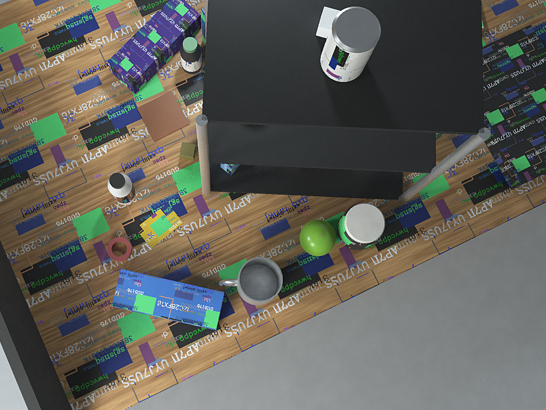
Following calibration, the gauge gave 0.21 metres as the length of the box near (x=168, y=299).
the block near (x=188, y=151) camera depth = 1.6 metres
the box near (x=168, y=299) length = 0.21 metres
